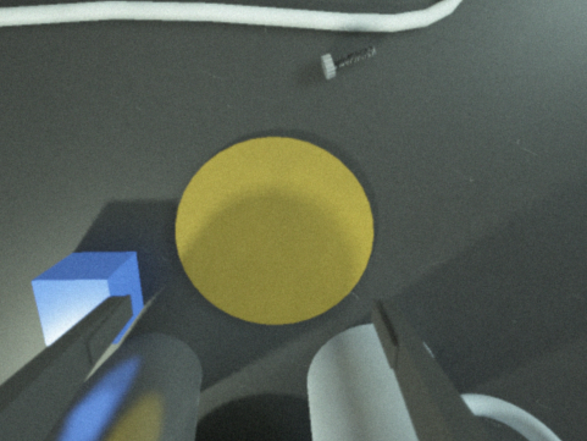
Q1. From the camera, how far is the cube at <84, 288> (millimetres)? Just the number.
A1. 149

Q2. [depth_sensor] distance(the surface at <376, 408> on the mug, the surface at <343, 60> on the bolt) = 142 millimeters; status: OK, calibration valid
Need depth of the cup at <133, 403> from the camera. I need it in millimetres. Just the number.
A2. 139

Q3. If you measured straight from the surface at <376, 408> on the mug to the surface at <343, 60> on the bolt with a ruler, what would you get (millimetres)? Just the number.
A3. 142

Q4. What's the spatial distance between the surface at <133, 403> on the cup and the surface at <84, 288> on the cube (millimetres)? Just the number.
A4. 51

